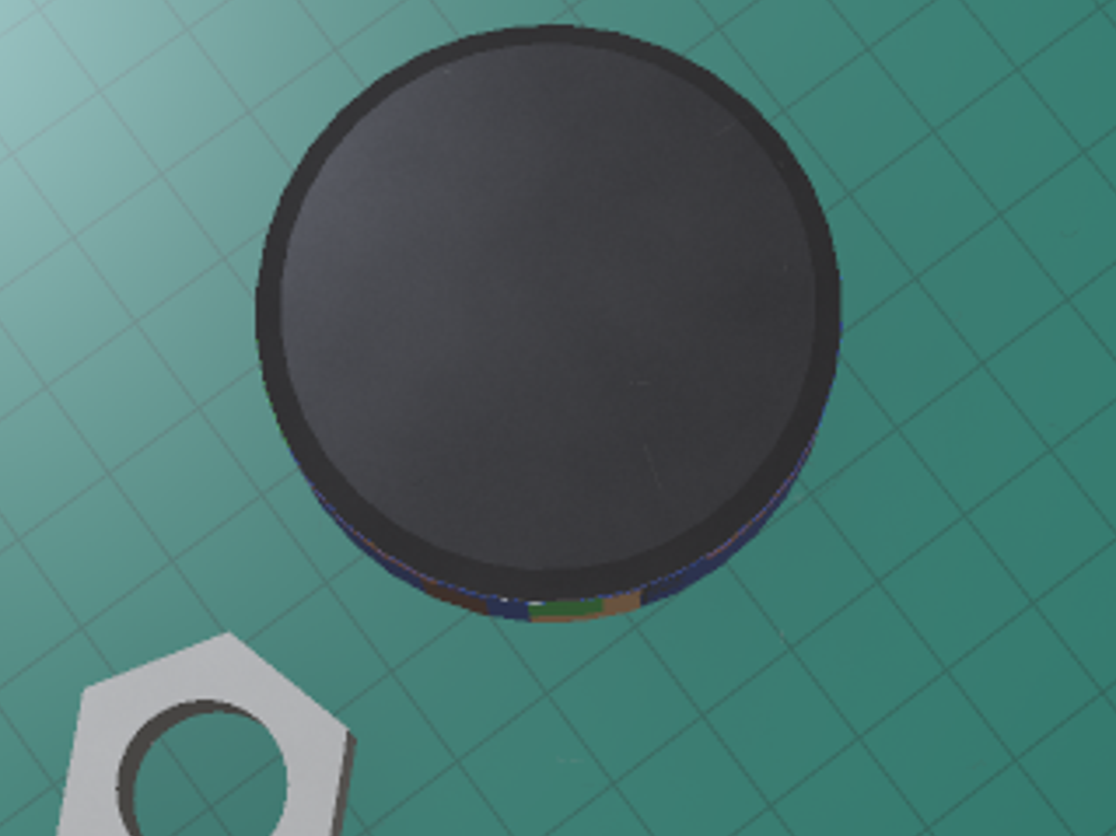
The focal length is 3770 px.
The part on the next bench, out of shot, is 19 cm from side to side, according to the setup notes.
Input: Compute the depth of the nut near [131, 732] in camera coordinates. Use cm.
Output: 54.1 centimetres
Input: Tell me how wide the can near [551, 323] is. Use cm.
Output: 8.4 centimetres
